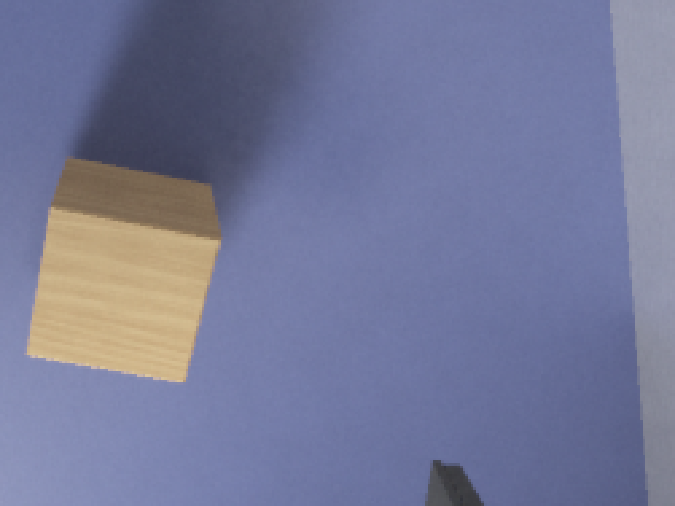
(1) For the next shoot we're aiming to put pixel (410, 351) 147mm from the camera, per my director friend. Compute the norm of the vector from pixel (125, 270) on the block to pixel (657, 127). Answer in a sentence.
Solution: That's roughly 128mm.
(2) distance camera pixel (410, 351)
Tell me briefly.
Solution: Around 248mm.
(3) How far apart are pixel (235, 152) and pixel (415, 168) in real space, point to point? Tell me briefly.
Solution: Approximately 47mm.
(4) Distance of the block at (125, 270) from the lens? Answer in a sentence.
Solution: The block at (125, 270) sits about 180mm away.
